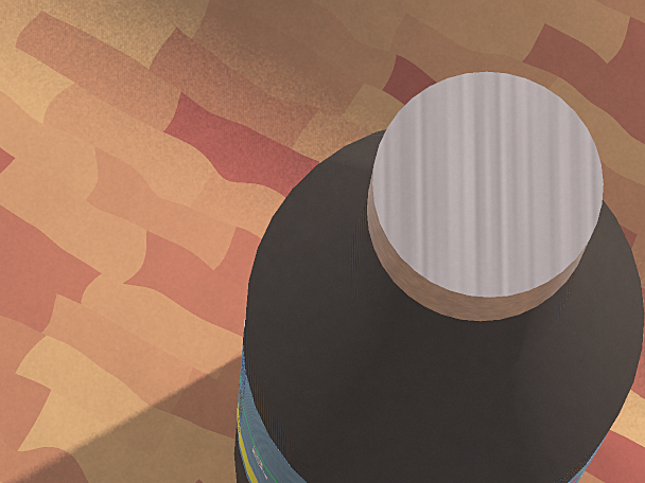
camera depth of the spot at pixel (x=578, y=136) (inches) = 22.6
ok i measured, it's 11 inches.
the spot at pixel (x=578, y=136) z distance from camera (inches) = 11
